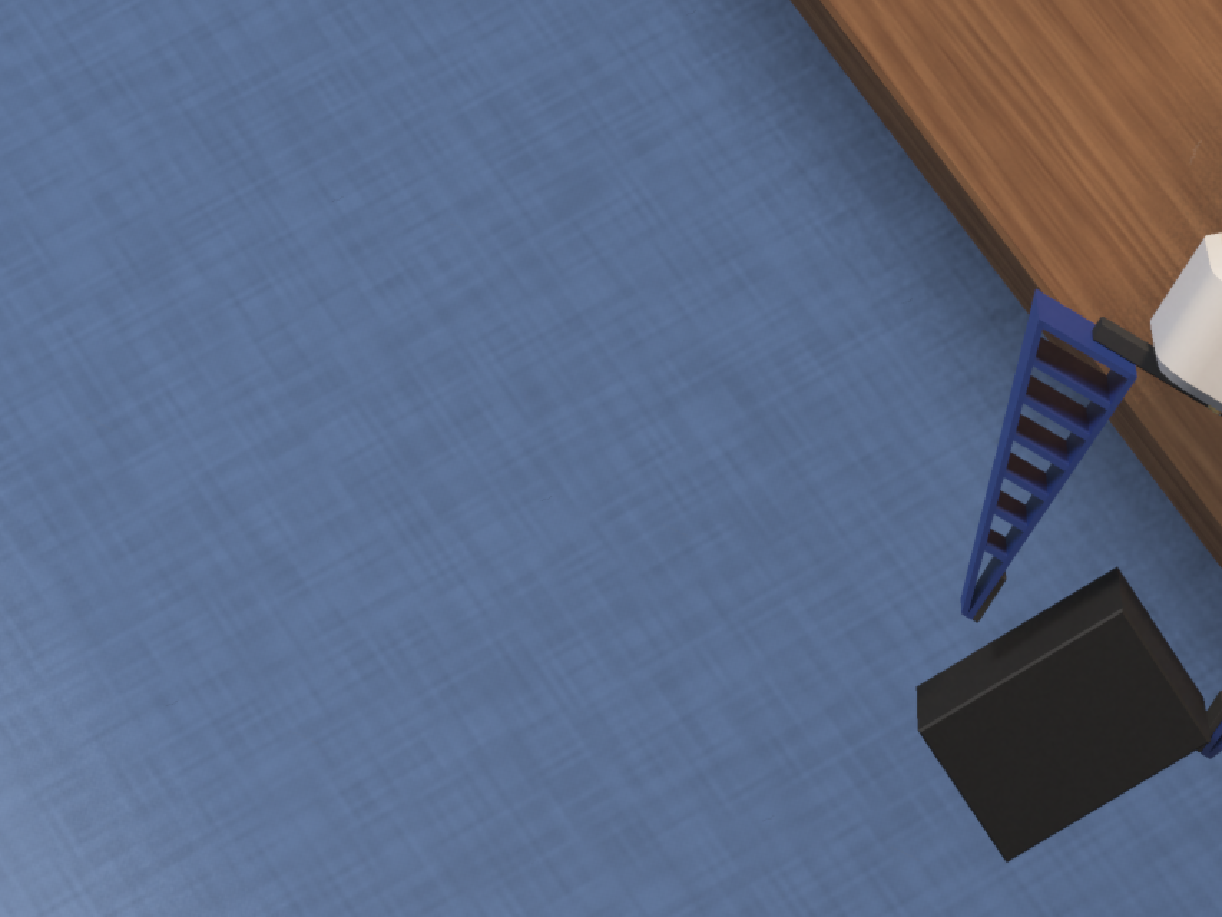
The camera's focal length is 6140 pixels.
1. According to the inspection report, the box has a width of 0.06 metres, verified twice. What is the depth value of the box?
1.43 metres
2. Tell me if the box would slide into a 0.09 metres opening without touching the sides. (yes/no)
yes
